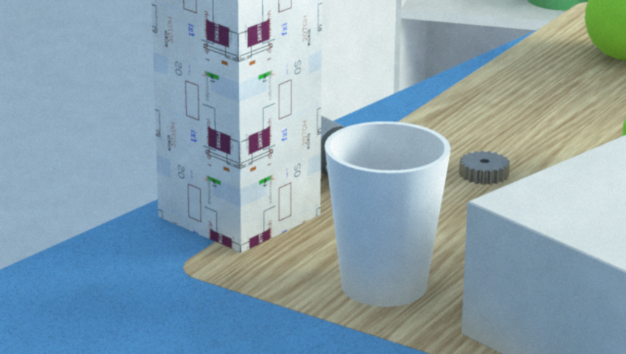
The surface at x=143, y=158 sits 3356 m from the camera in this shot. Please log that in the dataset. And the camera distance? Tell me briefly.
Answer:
That 3356 m doesn't fit this picture. I'd estimate 3356 millimeters.
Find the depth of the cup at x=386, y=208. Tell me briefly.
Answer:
1011 millimeters from the camera.
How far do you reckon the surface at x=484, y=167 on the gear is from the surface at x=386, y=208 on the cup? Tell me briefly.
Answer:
Somewhere around 195 millimeters.
